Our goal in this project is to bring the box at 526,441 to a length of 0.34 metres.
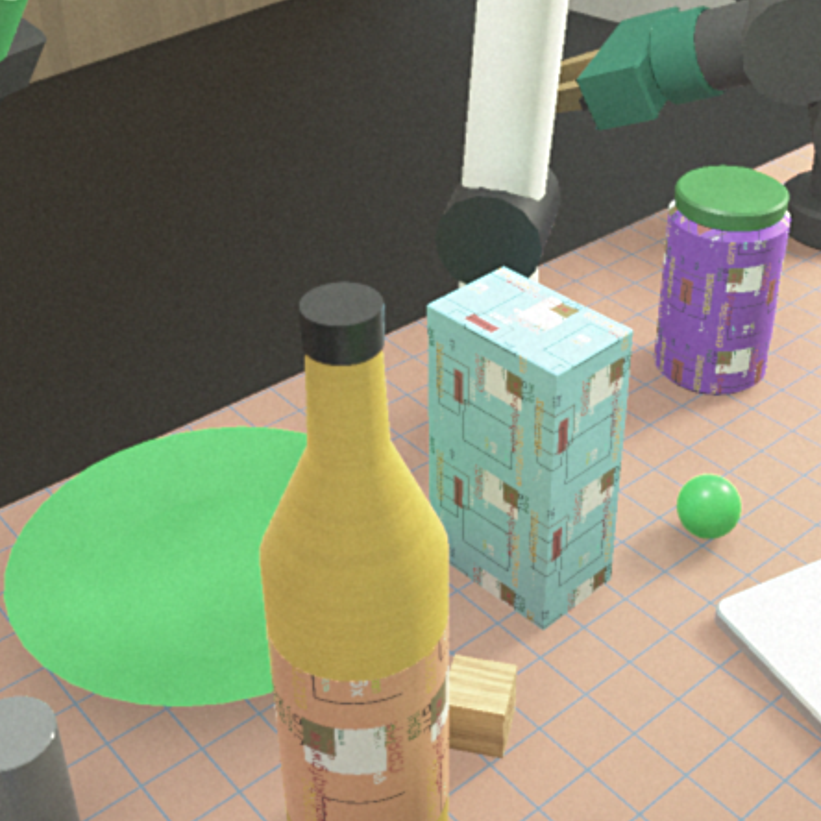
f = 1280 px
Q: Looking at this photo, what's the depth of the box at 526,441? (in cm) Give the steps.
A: True size ≈ 19.6 cm
Opposite edges: (529, 280), (529, 620)
Size in the image = 620 − 280 = 340 px
Distance from the camera = focal length × true size ÷ size in the image = 1280 × 19.6 ÷ 340 = 73.8 cm
